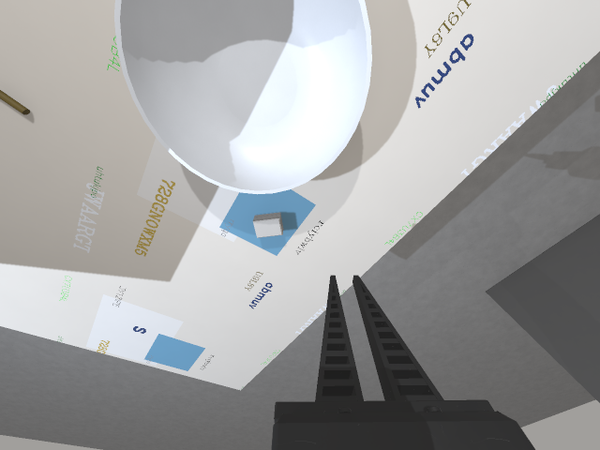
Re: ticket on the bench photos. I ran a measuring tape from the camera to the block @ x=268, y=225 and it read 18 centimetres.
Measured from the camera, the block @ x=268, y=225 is 18 centimetres away.
